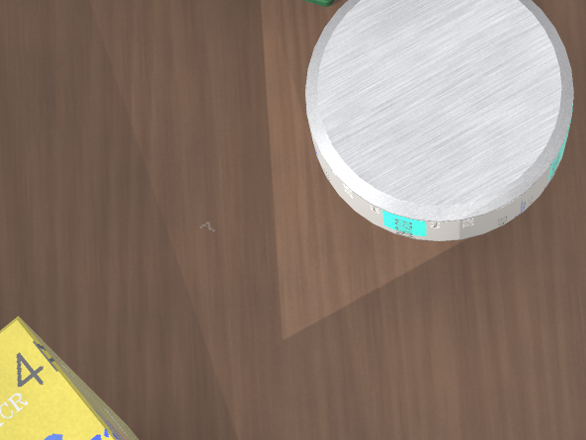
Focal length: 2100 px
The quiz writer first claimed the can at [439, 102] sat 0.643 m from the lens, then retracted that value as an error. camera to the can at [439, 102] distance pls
0.658 m

